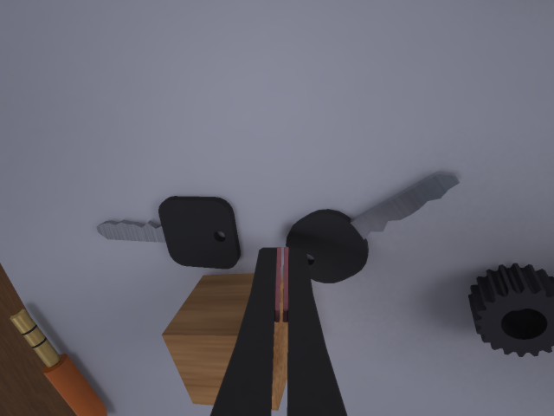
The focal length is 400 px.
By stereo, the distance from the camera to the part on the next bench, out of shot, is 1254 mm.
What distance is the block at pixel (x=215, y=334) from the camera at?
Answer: about 110 mm
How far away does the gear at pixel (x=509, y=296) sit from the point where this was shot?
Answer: about 101 mm
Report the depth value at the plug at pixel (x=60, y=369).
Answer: about 177 mm
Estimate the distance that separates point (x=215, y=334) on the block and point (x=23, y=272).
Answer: about 106 mm
